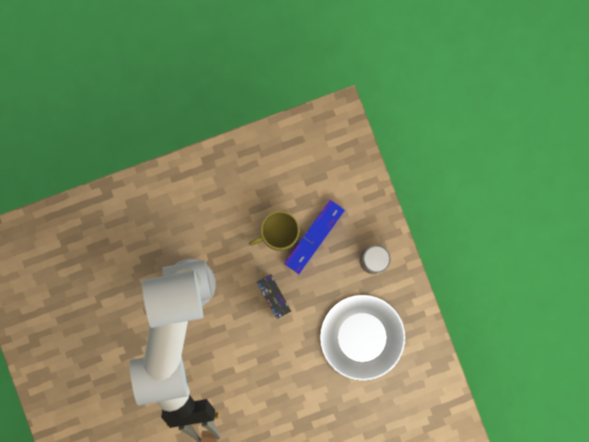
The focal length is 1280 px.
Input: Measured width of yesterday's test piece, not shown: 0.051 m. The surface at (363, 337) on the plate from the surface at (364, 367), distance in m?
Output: 0.07
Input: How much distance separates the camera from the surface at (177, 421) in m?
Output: 2.67
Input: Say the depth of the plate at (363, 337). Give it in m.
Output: 3.13
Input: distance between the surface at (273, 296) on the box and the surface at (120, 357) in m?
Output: 0.44
